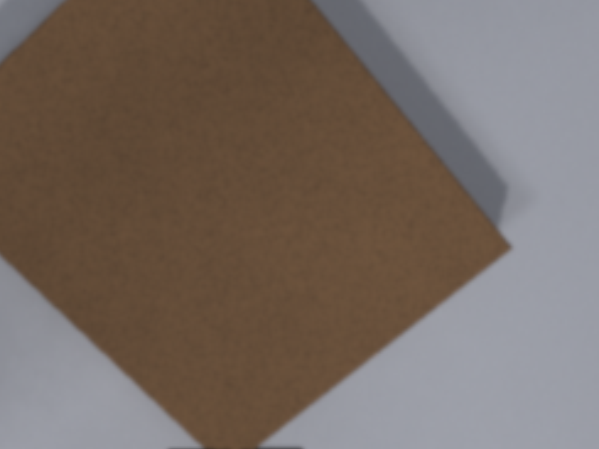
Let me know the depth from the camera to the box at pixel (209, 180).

Around 34 cm

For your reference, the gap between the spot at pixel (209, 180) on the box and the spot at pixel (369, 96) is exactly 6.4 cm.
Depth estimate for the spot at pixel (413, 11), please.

Around 34.8 cm

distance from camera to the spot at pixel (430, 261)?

Around 35.6 cm

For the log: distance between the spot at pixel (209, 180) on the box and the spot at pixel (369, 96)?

6.4 cm

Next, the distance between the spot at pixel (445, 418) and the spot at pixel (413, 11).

Around 17.1 cm

